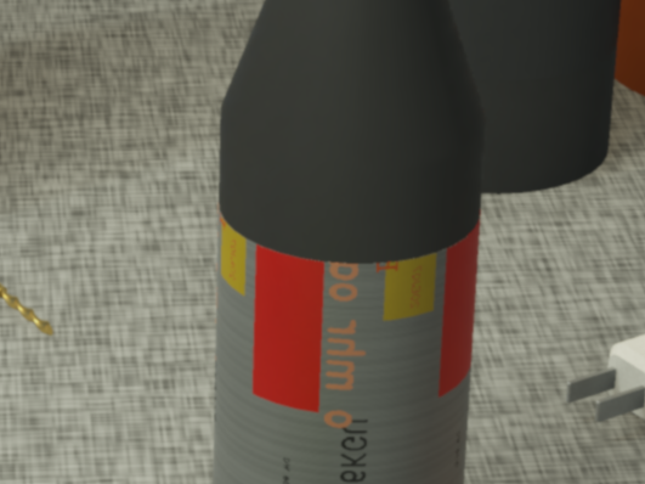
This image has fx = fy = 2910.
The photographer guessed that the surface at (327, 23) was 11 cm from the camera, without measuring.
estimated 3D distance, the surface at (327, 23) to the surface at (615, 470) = 21 cm
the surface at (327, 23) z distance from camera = 63 cm
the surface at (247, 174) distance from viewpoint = 64 cm
